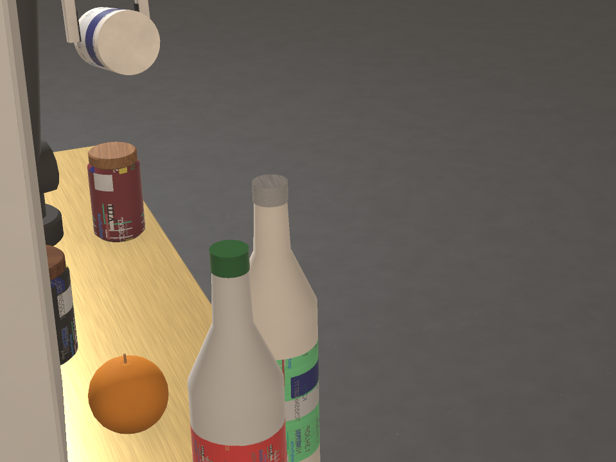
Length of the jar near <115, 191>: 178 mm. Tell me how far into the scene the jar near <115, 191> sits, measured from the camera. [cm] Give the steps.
Actual size = 17.8 cm (your figure)
Opposite edges: (111, 142), (120, 241)
Size in the image = sqrt((120 - 111)^2 + (241 - 142)^2) = 99 px
Focal length: about 1250 px
Depth = focal length * actual size / size in the image = 1250 * 17.8 / 99 = 224.7 cm
